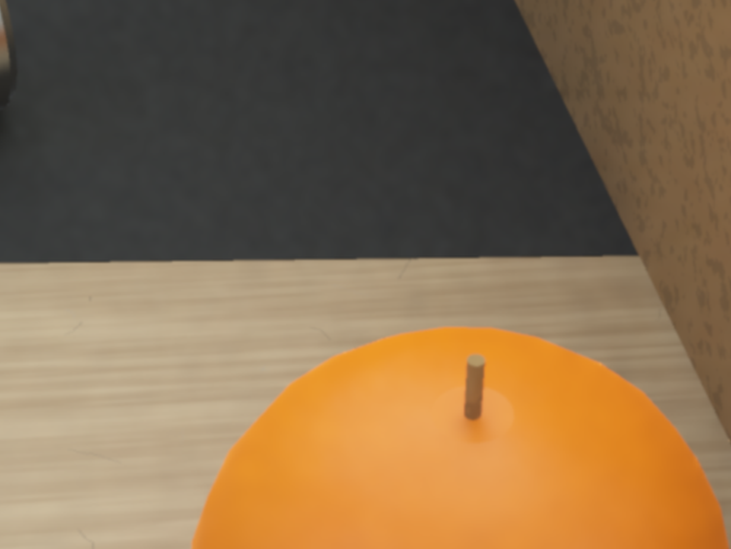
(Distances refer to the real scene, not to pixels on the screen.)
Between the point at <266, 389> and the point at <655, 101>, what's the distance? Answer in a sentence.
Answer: As the crow flies, the point at <266, 389> to the point at <655, 101> is 8.8cm.
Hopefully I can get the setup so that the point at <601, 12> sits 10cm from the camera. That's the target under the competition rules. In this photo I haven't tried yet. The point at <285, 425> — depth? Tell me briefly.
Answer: The point at <285, 425> is at a depth of 38.5cm.
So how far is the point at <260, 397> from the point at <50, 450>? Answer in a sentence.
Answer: Between the point at <260, 397> and the point at <50, 450>, the distance is 3.8cm.
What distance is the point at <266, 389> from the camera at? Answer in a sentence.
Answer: Relative to the camera, the point at <266, 389> sits at a depth of 48.6cm.
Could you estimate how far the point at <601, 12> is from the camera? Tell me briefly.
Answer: The depth of the point at <601, 12> is 51.7cm.
